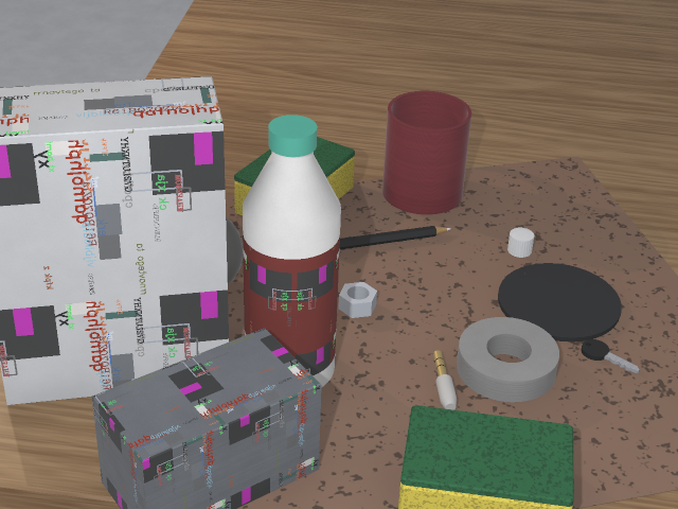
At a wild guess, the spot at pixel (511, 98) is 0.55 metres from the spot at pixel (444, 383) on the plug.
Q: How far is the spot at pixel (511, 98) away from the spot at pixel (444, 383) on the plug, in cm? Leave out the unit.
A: 46.1
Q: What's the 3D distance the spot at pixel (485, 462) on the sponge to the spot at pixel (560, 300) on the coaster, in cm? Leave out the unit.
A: 22.8
